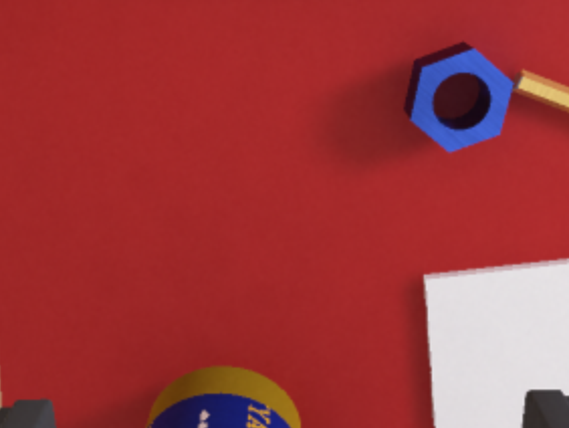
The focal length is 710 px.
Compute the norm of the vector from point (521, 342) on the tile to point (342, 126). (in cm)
It's about 9.4 cm.
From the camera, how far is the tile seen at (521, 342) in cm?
Estimated at 23.4 cm.
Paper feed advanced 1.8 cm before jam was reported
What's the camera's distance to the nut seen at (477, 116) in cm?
About 20.2 cm from the camera.
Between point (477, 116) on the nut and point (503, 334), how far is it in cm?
About 7.6 cm, straight-line.
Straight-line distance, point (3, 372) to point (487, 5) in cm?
The distance is about 19.4 cm.
